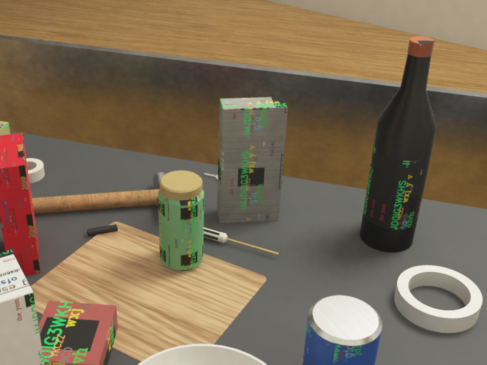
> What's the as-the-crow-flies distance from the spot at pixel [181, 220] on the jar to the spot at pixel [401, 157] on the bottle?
The spot at pixel [181, 220] on the jar and the spot at pixel [401, 157] on the bottle are 30 centimetres apart.
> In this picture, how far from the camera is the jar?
The depth of the jar is 87 centimetres.
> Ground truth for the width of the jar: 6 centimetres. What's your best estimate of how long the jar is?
The longest visible dimension of the jar is 14 centimetres.
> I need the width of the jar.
The jar measures 6 centimetres across.
